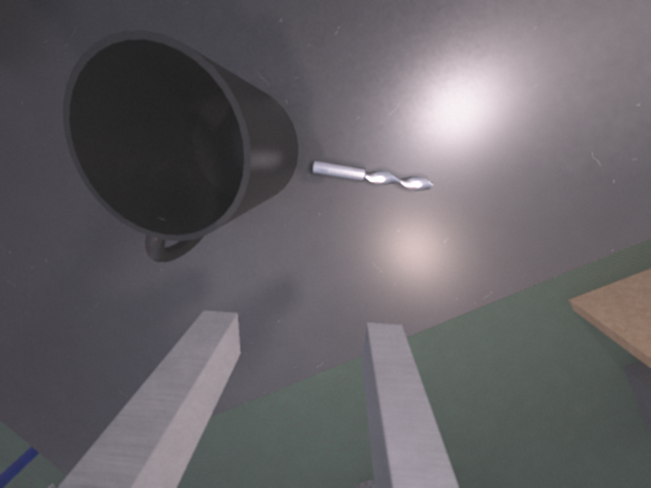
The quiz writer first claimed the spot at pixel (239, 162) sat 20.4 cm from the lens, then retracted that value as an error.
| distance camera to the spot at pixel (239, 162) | 21.6 cm. |
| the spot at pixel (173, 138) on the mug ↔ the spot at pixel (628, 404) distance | 212.3 cm. |
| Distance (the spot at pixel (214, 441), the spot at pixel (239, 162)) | 214.8 cm. |
